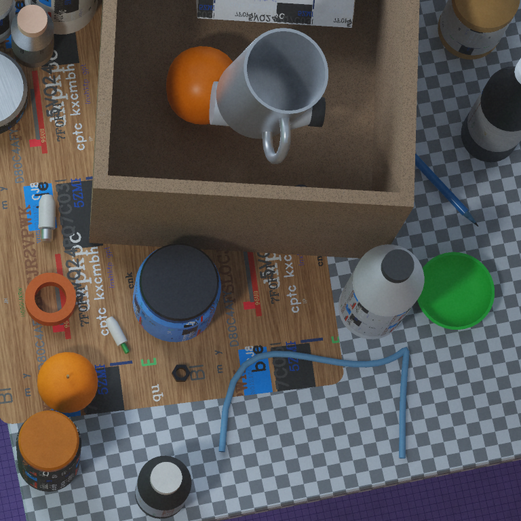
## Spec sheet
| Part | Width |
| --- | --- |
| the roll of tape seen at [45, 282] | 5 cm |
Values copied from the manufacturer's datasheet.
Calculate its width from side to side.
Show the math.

Physical size ≈ 5.0 cm (given)
No estimate is needed, so the answer is 5.0 cm.
